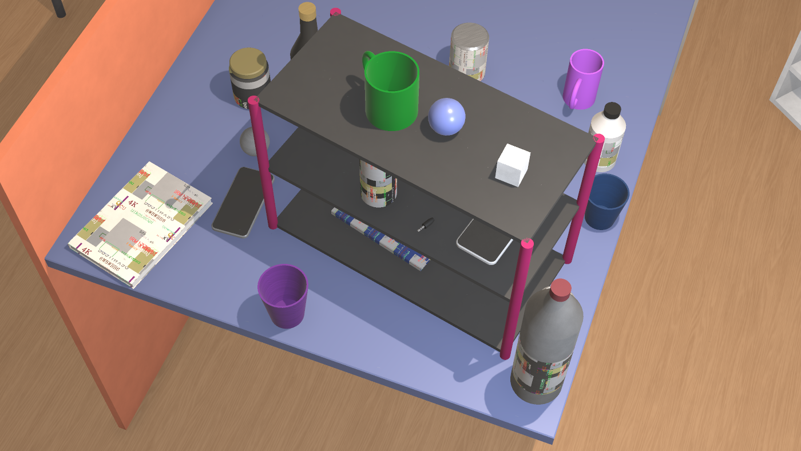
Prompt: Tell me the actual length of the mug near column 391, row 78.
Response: 0.12 metres

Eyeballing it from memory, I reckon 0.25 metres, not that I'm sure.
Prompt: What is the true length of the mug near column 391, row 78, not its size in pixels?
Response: 0.12 metres

